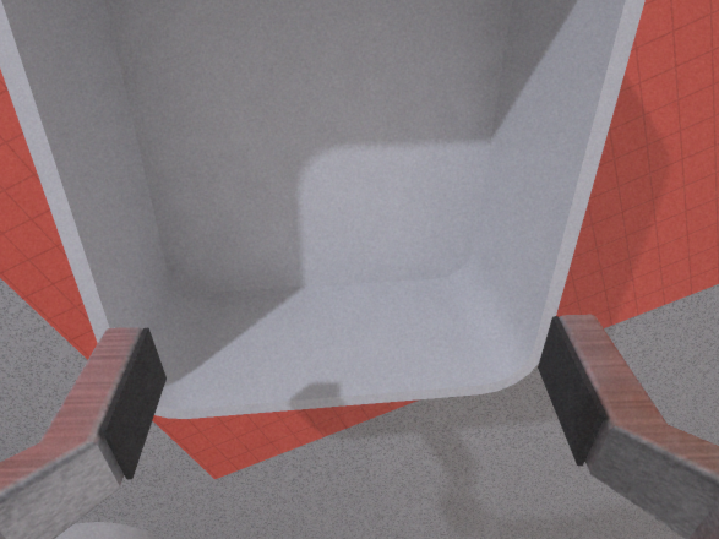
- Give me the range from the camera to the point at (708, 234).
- 27.4 centimeters
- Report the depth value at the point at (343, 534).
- 39.3 centimeters
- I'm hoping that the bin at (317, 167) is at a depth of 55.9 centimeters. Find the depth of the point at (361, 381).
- 20.4 centimeters
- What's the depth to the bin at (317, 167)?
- 22.3 centimeters
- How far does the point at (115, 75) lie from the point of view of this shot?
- 18.6 centimeters
